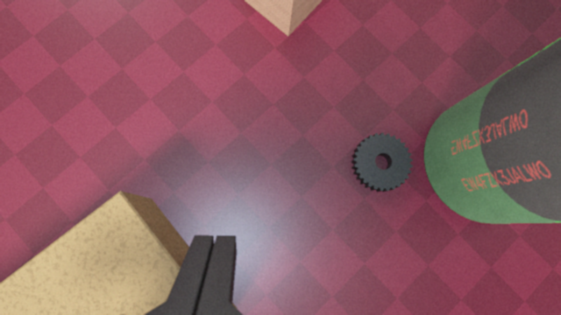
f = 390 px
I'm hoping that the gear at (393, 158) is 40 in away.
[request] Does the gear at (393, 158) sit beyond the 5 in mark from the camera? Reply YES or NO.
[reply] YES.
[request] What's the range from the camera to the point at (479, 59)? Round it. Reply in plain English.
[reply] In camera coordinates, the point at (479, 59) has a depth of 9 in.
